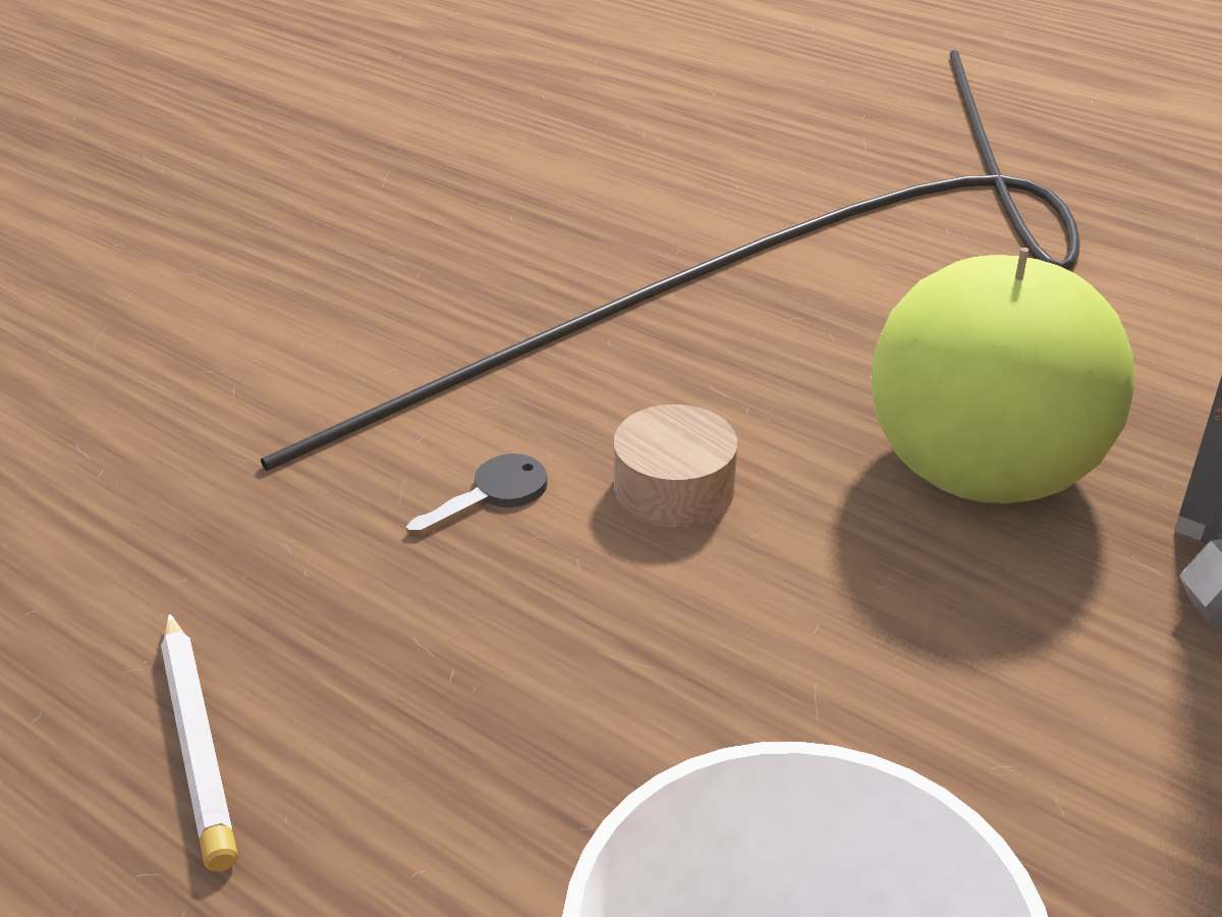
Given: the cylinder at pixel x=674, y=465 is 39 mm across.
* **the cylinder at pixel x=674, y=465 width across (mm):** 39
